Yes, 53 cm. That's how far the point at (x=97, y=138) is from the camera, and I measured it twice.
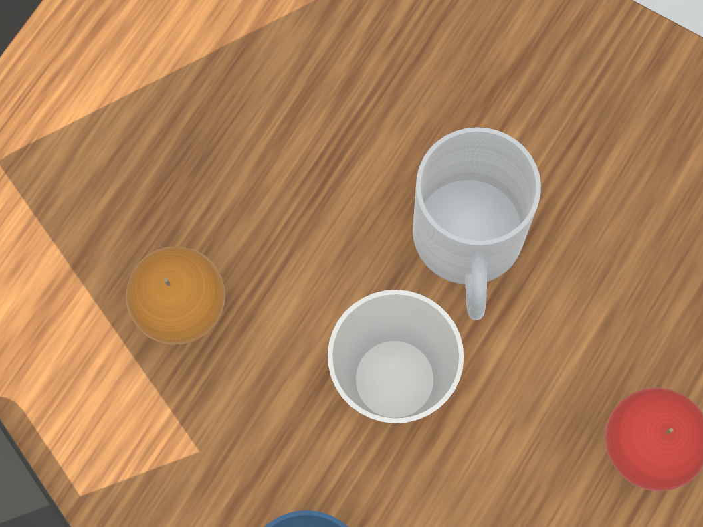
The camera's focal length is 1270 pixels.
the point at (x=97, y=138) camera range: 53 cm
